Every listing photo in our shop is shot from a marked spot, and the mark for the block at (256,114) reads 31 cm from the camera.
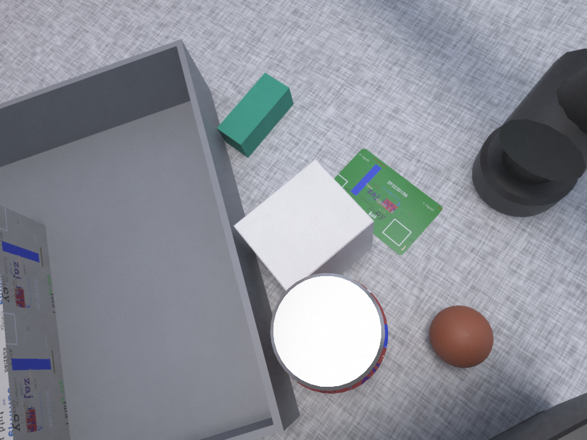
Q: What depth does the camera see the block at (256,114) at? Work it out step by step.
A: Depth = 31.0 cm (from the question)
There's nothing to calculate: the depth is 31.0 cm.
